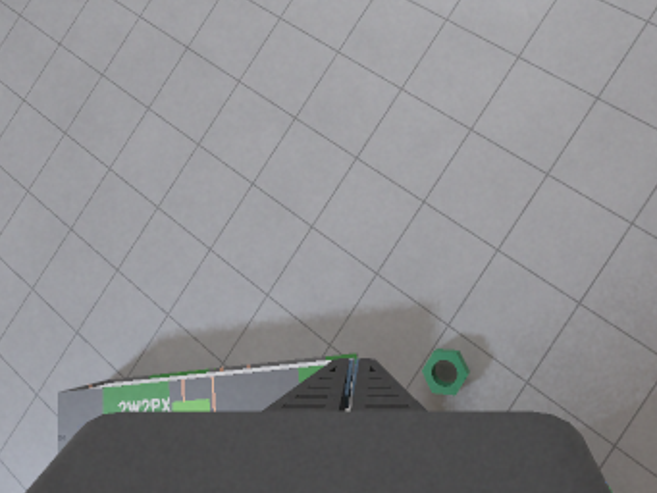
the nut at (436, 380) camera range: 0.265 m
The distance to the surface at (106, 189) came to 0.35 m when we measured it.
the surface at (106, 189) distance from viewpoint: 0.35 m
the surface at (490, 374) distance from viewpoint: 0.261 m
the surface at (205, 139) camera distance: 0.327 m
